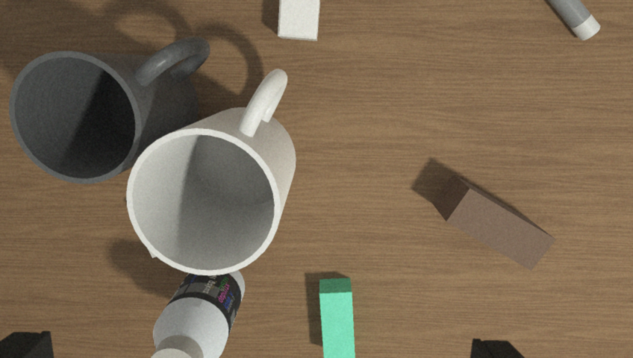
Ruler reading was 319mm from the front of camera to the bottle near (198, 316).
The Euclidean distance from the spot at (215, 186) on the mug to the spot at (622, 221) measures 368mm.
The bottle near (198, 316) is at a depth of 319mm.
